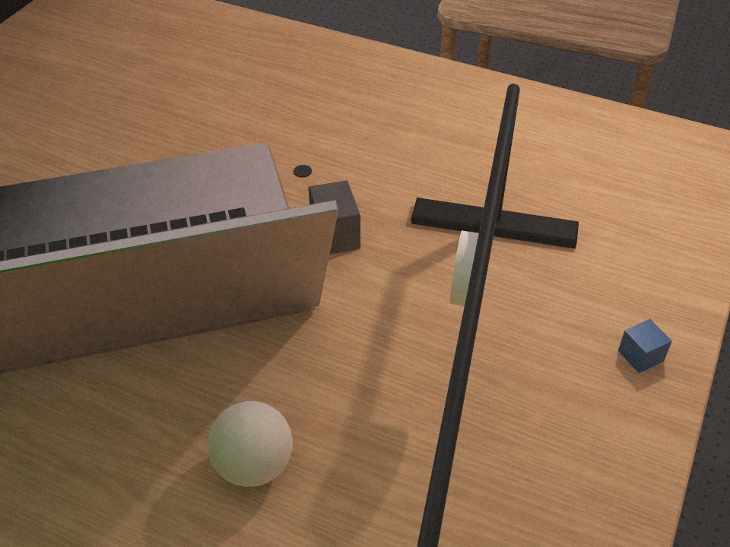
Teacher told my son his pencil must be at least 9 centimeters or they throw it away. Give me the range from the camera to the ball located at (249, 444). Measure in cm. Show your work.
Physical size ~ 6.1 cm
Edges: (207, 444), (292, 444)
Size in pixels = 292 - 207 = 85 px
Focal length ~ 890 px
Distance from the camera = focal length * physical size / size in pixels = 890 * 6.1 / 85 = 63.9 cm
